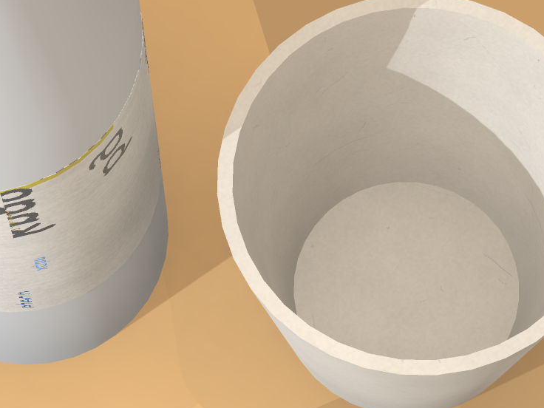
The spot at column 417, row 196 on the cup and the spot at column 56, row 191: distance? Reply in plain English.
It's about 12.8 cm.
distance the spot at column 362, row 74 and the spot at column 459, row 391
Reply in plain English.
About 6.8 cm apart.
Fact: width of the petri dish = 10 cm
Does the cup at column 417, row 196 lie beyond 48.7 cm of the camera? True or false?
true
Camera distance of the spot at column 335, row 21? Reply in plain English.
Its depth is about 59.4 cm.
